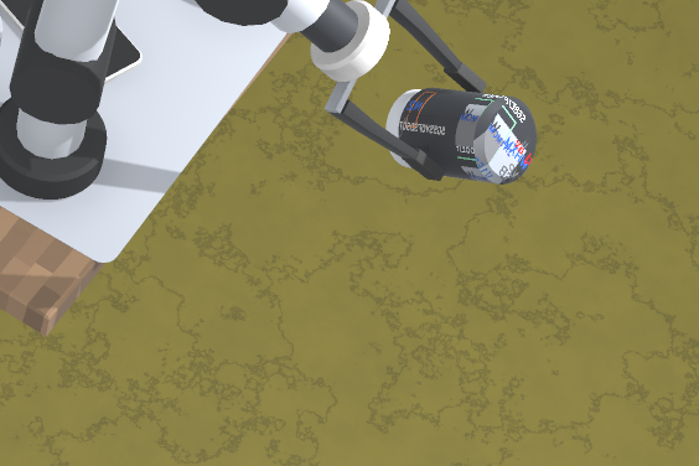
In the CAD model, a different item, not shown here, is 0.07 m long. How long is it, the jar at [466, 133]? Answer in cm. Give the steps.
Distance: about 268.0 cm
Edge pixels: (387, 123), (536, 144)
Apparent size = sqrt((536 - 387)^2 + (144 - 123)^2) = 150 px
Focal length: about 3290 px
Actual size = distance * apparent size / focal length = 268.0 * 150 / 3290 = 12.2 cm
